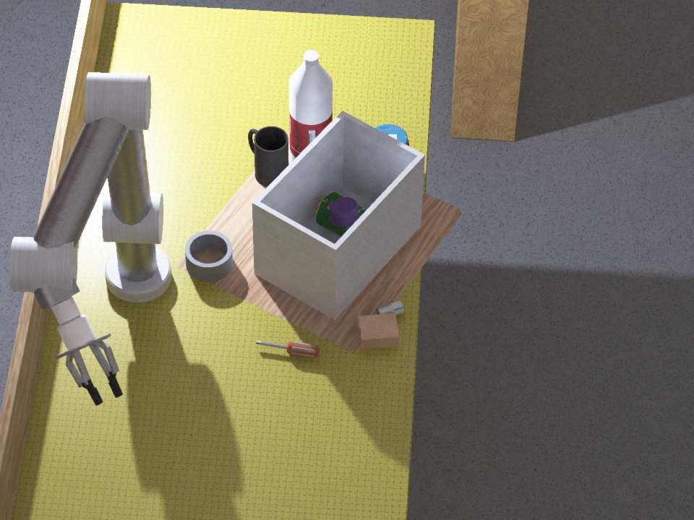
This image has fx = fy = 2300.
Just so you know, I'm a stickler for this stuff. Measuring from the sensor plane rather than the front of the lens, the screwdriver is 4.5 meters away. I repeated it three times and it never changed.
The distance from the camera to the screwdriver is 4.5 meters.
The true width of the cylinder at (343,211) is 0.06 meters.
